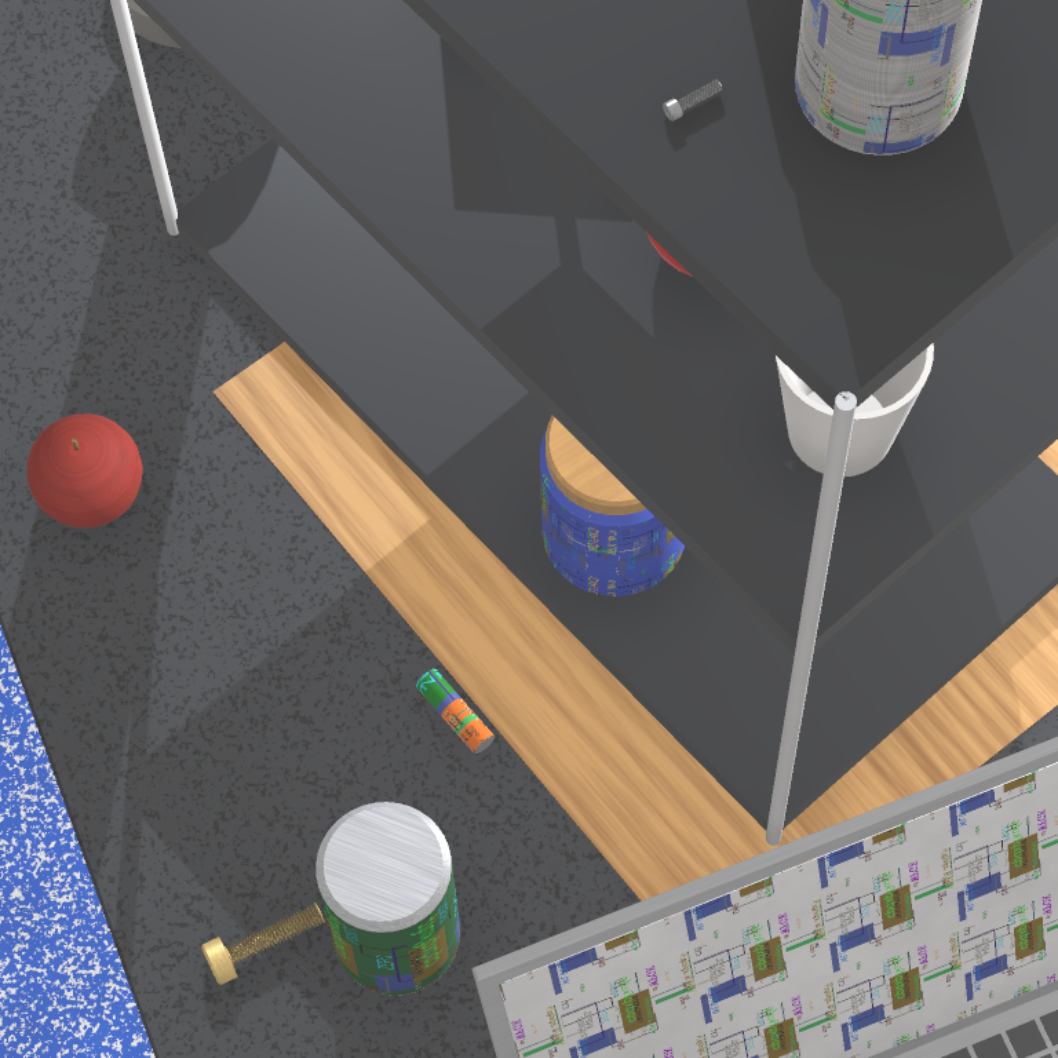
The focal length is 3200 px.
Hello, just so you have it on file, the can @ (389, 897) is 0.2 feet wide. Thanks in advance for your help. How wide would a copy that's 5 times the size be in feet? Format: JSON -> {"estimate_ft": 1}
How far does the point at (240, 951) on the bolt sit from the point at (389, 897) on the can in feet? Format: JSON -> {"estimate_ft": 0.4}
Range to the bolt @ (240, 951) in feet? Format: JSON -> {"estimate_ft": 5.2}
